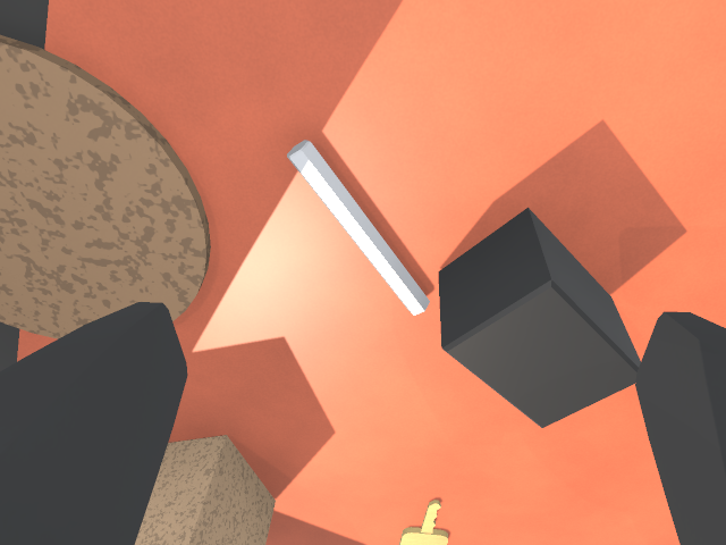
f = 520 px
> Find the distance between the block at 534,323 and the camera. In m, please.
About 0.128 m.
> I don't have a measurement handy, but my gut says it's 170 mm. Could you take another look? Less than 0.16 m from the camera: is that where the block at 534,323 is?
Yes.
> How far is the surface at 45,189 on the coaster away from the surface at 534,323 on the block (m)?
About 0.141 m.
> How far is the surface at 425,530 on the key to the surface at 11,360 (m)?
About 0.2 m.
